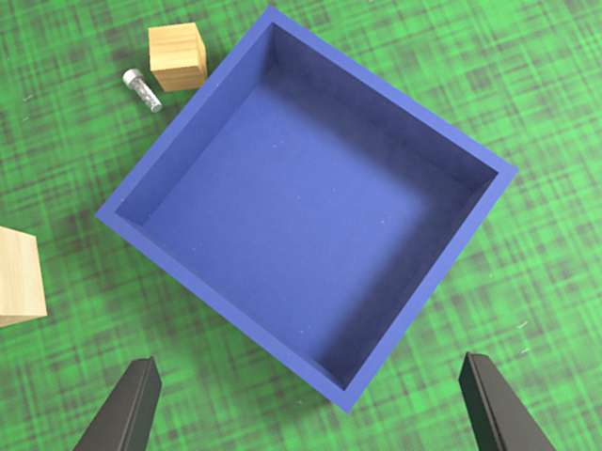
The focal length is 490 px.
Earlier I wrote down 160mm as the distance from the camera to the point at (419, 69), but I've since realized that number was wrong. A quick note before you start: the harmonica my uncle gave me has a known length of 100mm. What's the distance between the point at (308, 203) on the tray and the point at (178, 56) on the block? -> 120mm.
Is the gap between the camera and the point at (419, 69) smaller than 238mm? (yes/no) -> No.
